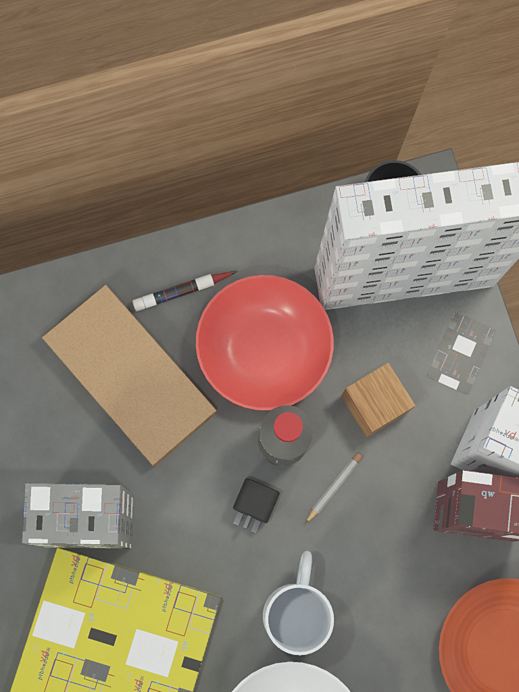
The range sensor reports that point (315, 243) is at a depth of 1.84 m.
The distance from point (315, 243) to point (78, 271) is 0.37 m.
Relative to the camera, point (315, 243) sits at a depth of 1.84 m.
